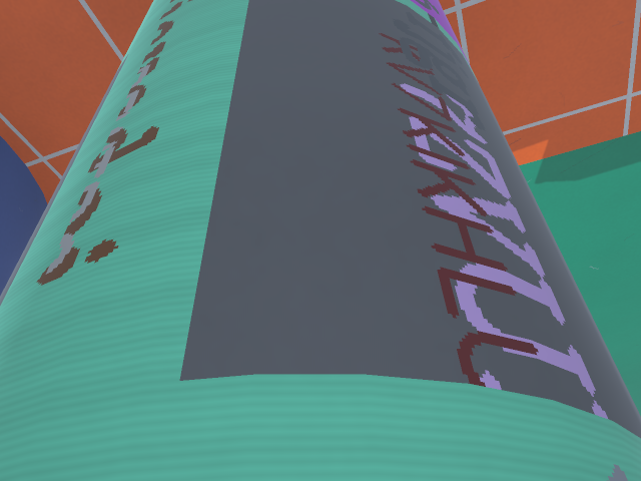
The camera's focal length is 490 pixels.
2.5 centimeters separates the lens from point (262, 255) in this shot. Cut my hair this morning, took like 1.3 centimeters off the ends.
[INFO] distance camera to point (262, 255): 2.5 centimeters.
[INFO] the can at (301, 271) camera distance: 2.4 centimeters.
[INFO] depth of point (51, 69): 11.1 centimeters.
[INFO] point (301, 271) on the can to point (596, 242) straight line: 16.1 centimeters.
